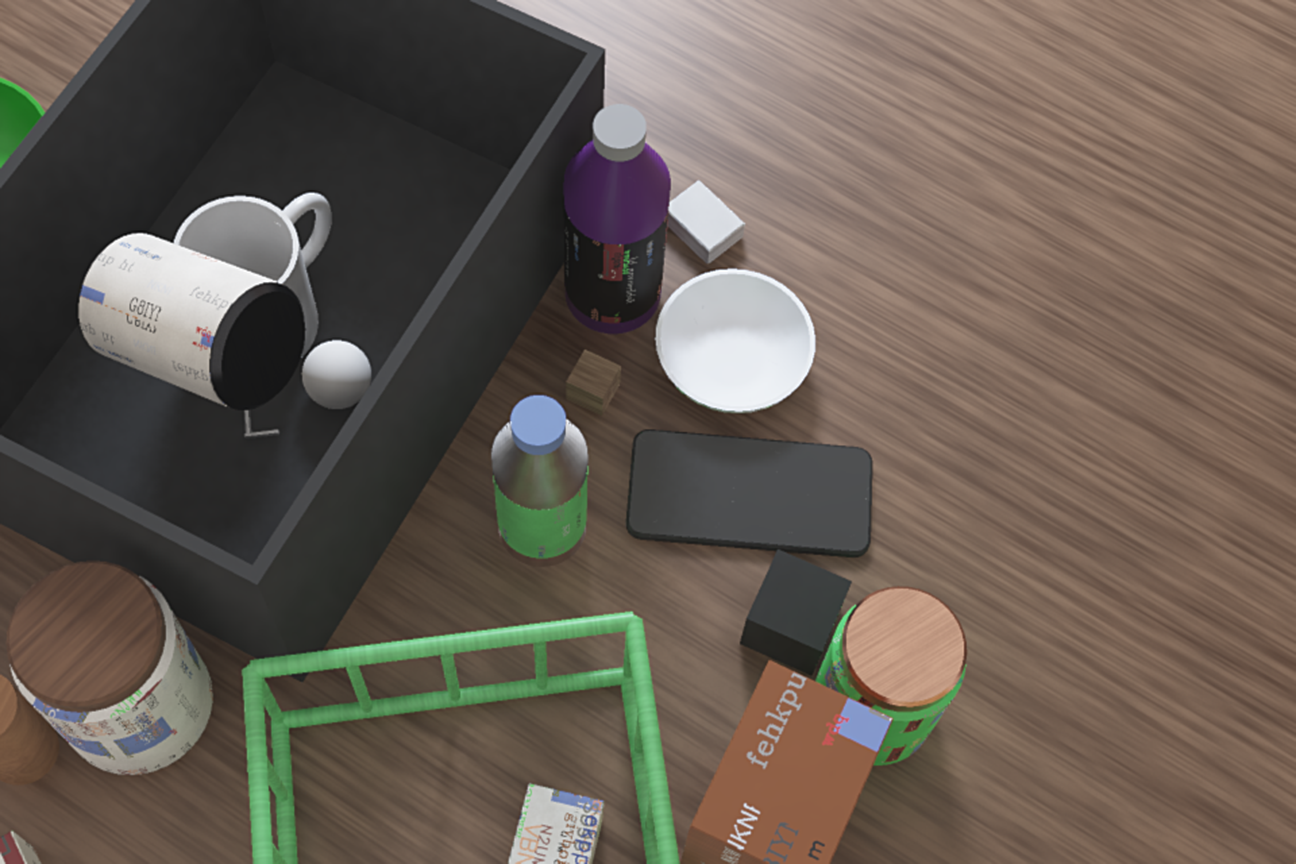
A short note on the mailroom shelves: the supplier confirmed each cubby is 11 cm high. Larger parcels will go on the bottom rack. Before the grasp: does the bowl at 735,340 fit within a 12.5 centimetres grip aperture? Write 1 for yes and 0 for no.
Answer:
1
